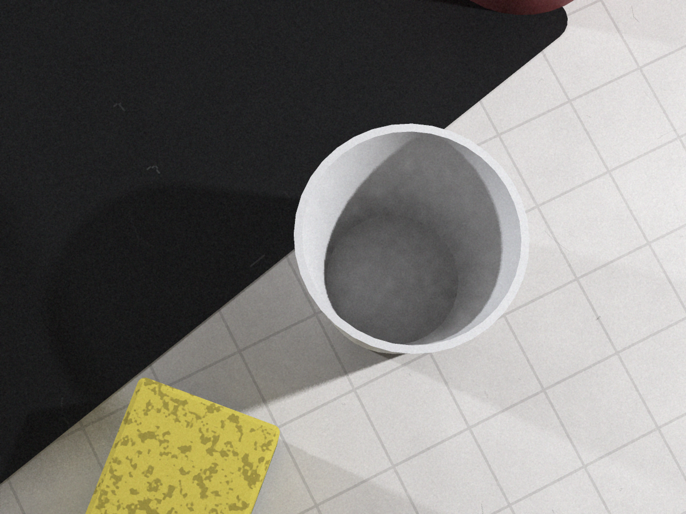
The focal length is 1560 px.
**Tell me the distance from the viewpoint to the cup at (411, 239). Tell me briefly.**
I'd say 638 millimetres.

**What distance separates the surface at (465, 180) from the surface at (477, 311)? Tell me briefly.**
About 50 millimetres, straight-line.

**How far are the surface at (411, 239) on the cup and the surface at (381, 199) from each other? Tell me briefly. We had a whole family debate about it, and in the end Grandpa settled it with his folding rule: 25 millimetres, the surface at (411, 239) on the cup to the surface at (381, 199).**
The answer is 25 millimetres.

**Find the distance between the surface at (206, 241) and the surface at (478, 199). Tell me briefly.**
116 millimetres

